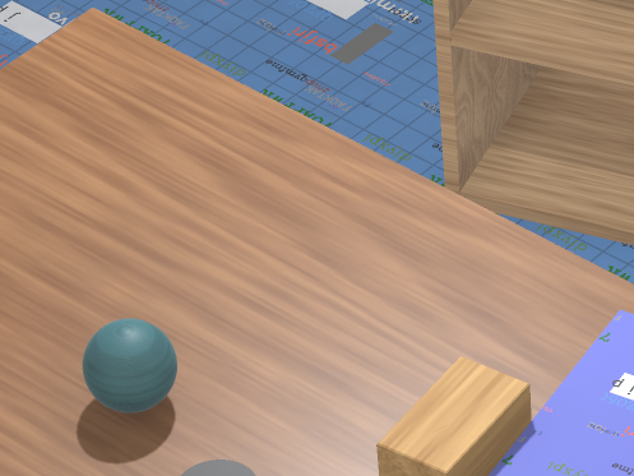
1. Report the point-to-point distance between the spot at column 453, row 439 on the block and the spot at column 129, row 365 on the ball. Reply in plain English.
Close to 0.14 meters.
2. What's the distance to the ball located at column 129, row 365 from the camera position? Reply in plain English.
Approximately 1.53 meters.
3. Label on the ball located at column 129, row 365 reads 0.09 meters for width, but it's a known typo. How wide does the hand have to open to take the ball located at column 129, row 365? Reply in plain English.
Just about 0.04 meters.
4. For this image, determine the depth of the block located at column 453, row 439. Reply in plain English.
Close to 1.5 meters.
